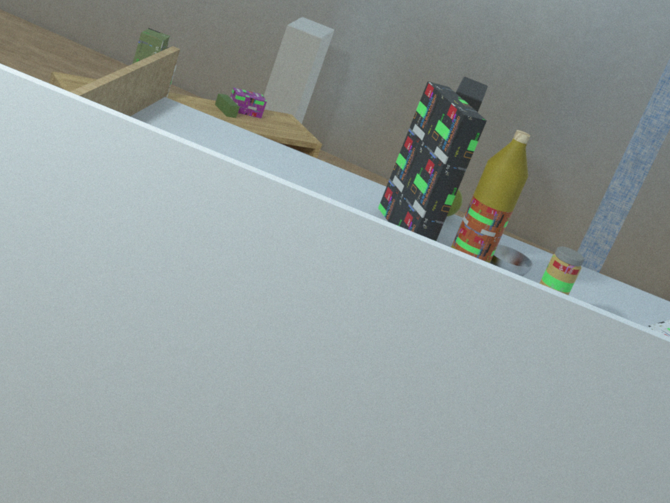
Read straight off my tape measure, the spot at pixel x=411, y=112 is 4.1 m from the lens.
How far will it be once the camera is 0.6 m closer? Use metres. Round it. That would be 3.5 m.
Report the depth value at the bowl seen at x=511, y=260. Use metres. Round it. The depth is 1.8 m.
